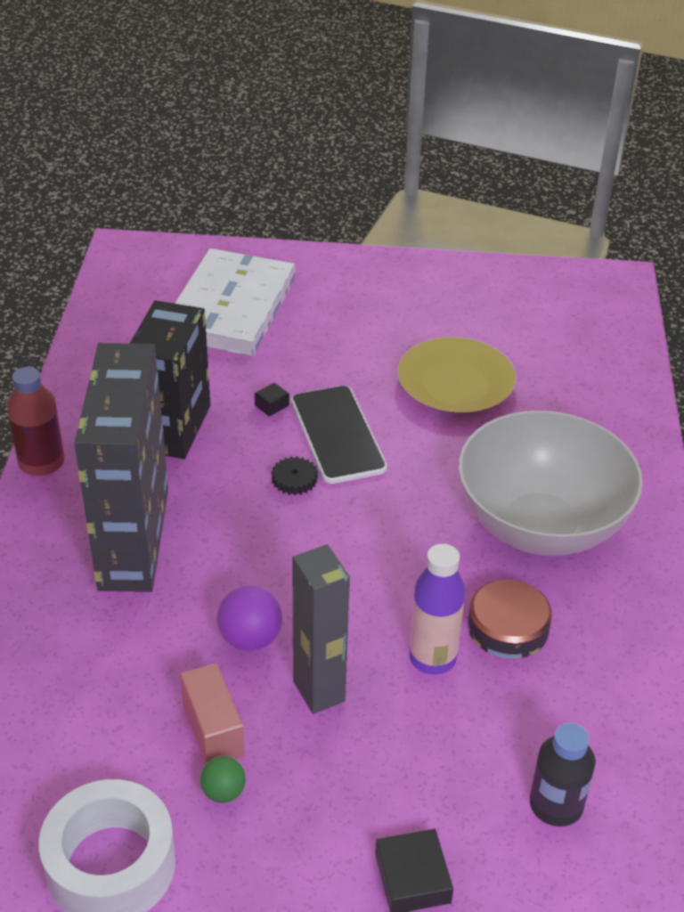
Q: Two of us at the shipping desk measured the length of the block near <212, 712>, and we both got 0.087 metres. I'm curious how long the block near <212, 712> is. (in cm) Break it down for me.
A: Actual size = 8.7 cm (given)
So the length is 8.7 cm.
